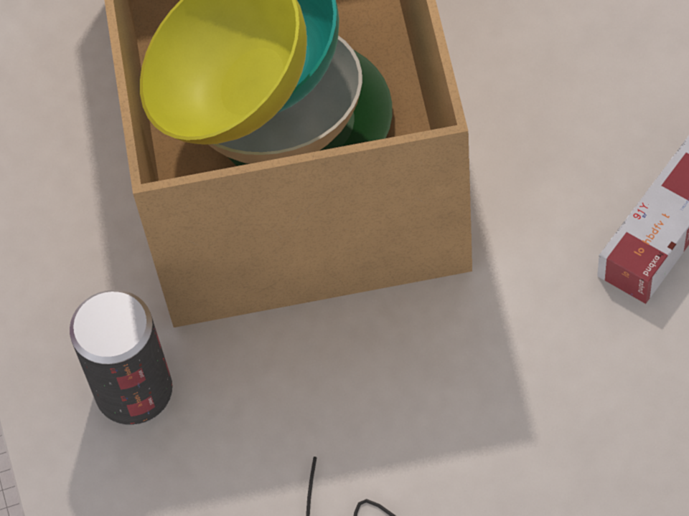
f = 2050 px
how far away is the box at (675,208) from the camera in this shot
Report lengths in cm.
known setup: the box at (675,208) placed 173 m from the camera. Roughly 173 centimetres. The 173 m figure must have the wrong number or unit.
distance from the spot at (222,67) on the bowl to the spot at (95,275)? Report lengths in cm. Straight line: 22 centimetres.
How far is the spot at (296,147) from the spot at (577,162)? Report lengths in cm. approx 27 centimetres
